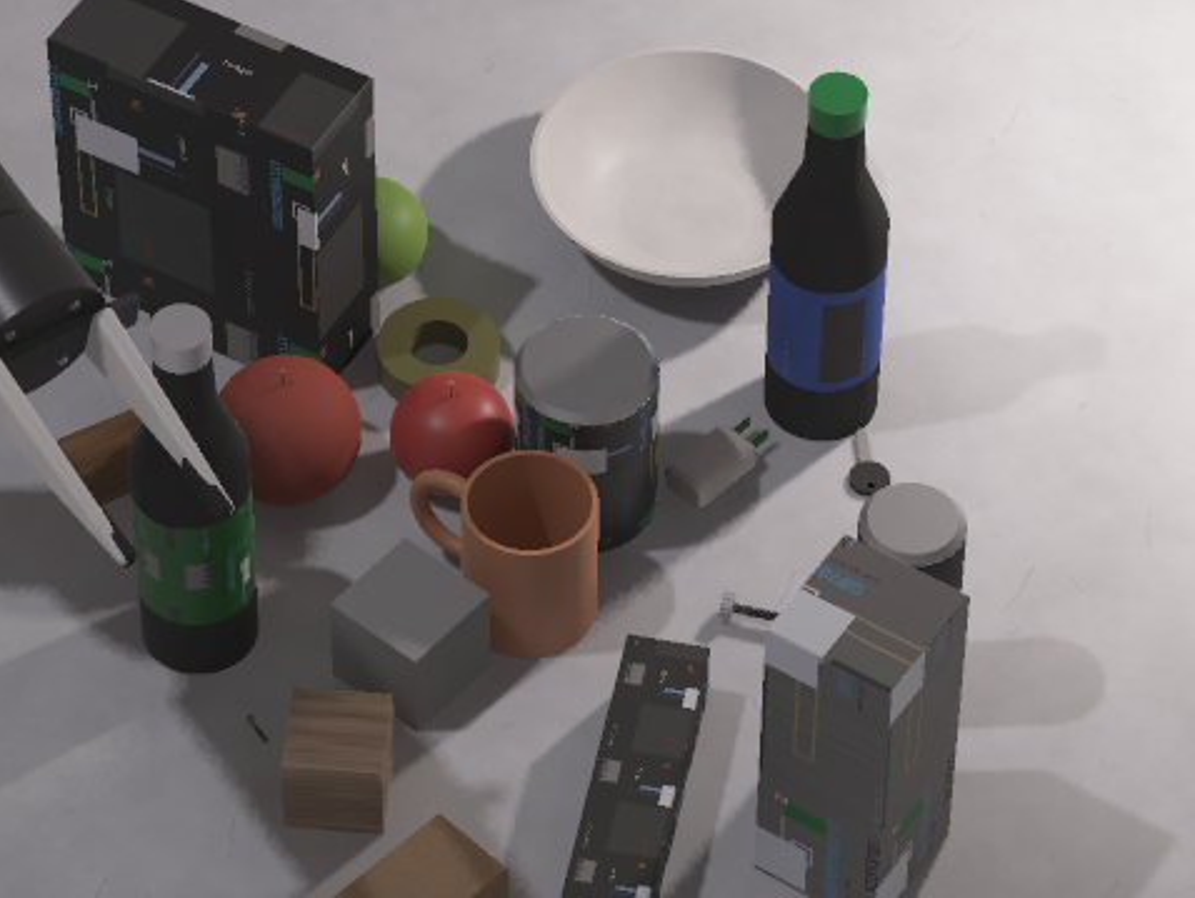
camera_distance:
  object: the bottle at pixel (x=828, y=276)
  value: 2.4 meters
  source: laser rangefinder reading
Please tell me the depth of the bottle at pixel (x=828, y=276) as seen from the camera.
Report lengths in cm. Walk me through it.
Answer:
Depth = 240.0 cm (given)
There's nothing to calculate: the depth is 240.0 cm.
